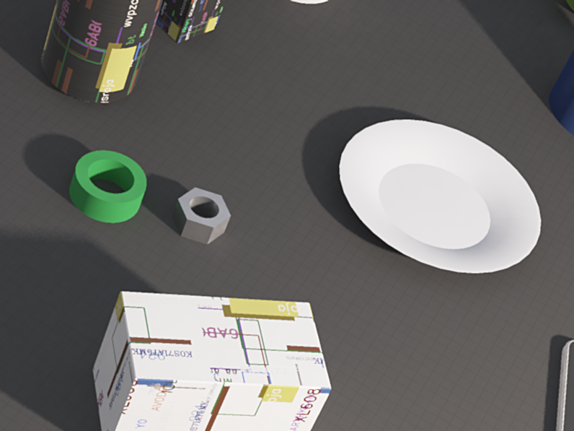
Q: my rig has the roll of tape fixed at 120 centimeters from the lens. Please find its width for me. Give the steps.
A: Distance ≈ 120.0 cm (from the question)
Edge pixels: (73, 176), (142, 196)
Size in the image = sqrt((142 - 73)^2 + (196 - 176)^2) = 72 px
Focal length ≈ 1780 px
True size = distance * size in the image / focal length = 120.0 * 72 / 1780 = 4.9 cm
